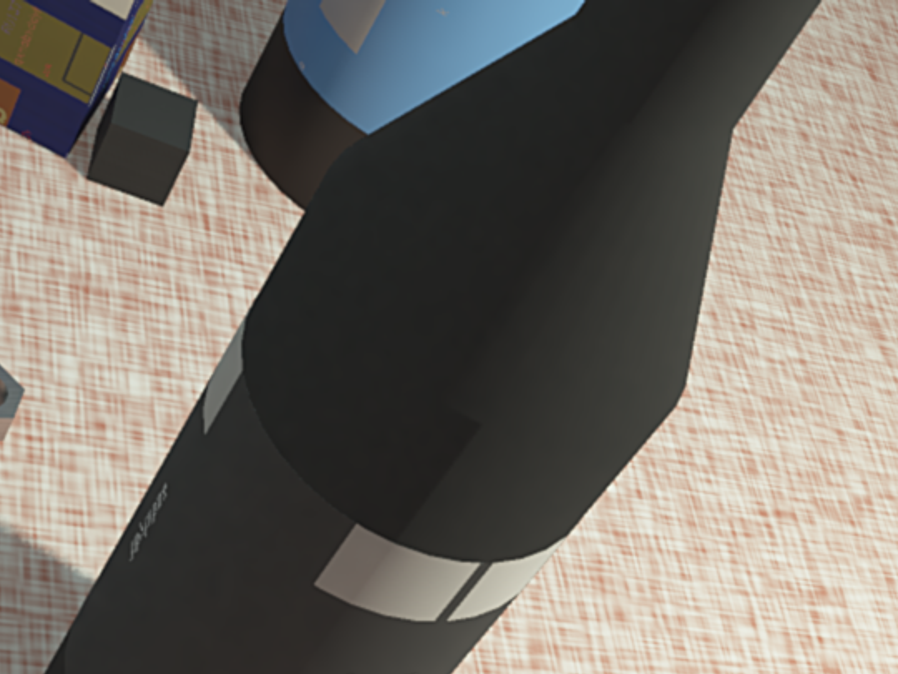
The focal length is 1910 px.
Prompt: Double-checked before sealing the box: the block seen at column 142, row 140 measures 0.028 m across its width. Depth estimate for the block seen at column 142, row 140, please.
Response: 0.571 m

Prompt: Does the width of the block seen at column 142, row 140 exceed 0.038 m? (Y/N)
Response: N

